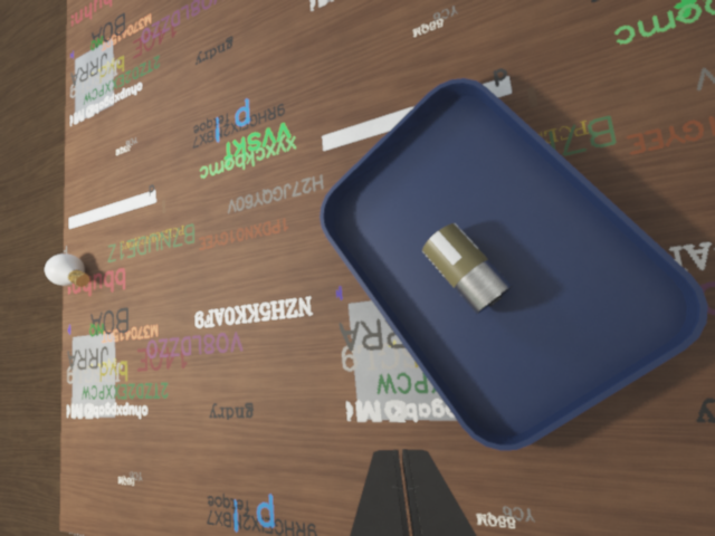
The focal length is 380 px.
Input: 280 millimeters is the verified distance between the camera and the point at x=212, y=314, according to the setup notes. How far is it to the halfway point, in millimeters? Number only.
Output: 140
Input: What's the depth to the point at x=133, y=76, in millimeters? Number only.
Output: 344
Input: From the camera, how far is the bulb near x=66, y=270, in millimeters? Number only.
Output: 324
